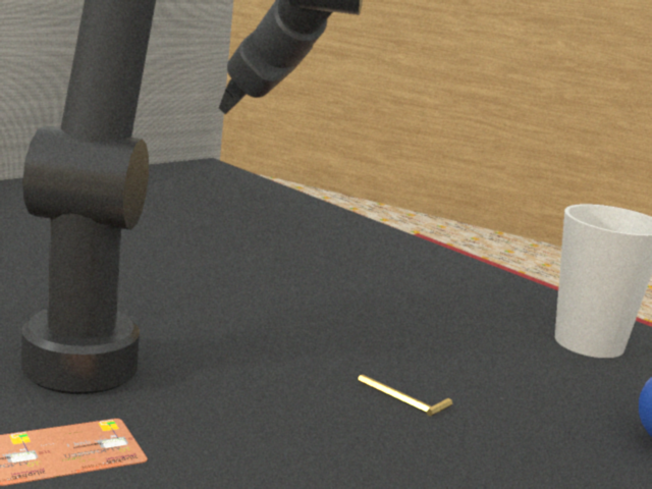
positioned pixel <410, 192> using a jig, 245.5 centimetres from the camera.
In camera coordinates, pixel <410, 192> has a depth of 245.5 centimetres.
